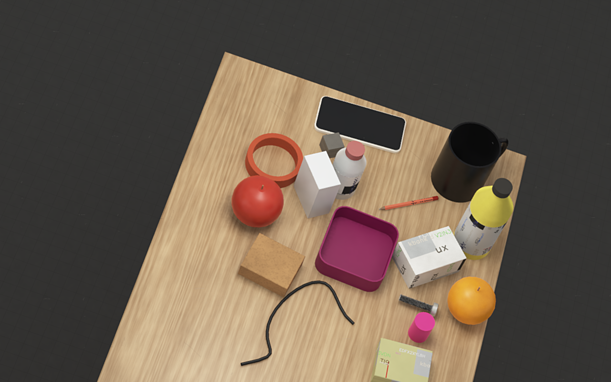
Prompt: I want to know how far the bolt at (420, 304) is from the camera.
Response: 2.6 metres

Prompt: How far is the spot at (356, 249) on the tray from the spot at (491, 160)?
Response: 0.3 metres

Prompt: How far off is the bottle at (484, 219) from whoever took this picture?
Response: 2.6 metres

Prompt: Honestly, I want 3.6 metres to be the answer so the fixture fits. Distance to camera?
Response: 2.6 metres

